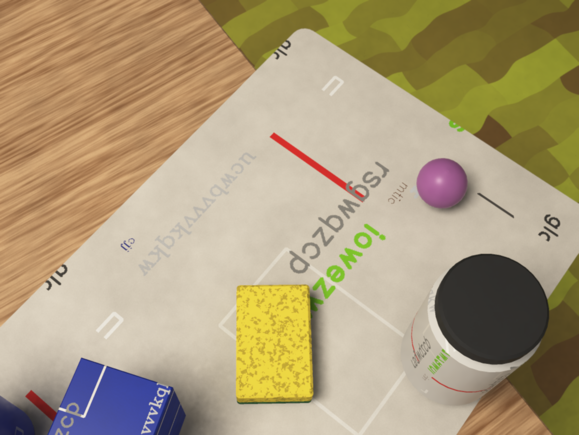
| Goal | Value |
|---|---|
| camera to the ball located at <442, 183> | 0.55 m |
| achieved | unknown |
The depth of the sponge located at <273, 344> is 0.58 m.
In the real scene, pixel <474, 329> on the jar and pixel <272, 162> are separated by 0.265 m, point to point.
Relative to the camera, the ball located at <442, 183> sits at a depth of 0.627 m.
